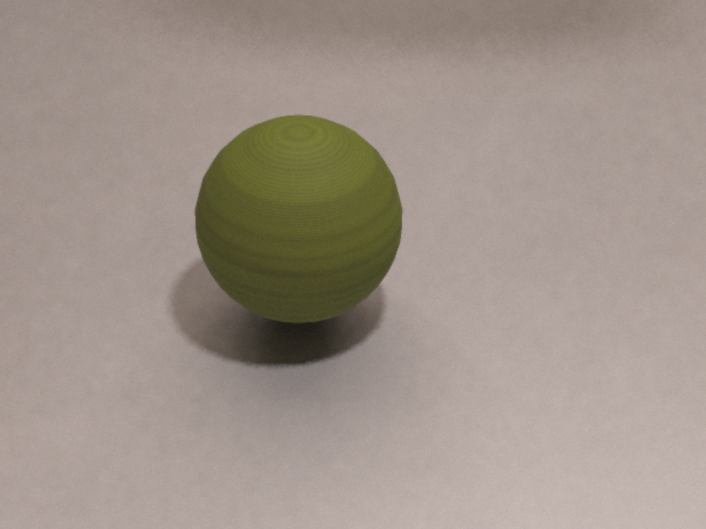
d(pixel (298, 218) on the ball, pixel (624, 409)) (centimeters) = 10
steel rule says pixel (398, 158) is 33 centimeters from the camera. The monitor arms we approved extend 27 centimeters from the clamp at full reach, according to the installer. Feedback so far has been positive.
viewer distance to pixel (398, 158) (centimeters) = 33
